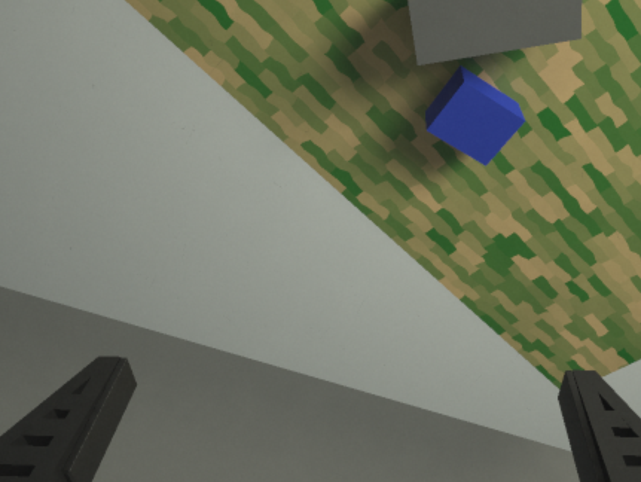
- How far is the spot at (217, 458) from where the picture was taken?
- Around 1.901 metres
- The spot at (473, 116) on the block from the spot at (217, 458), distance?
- Around 1.763 metres
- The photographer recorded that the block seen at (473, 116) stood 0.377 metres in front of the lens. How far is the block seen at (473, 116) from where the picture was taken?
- 0.377 metres
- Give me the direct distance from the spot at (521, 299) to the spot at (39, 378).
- Around 1.582 metres
